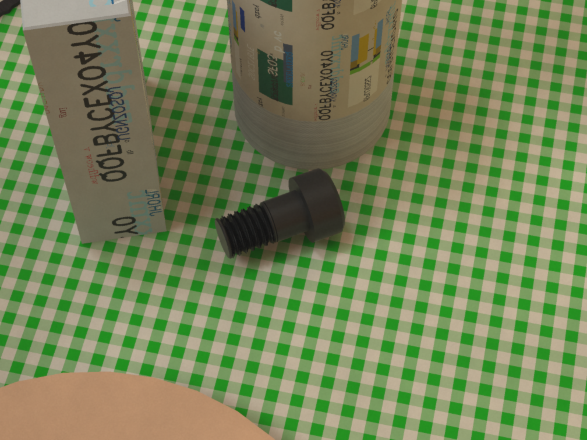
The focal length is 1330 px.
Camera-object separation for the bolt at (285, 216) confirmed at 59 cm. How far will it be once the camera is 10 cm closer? Going by the figure you gave, it's 49 cm.
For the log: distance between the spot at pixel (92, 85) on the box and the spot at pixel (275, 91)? It comes to 10 cm.
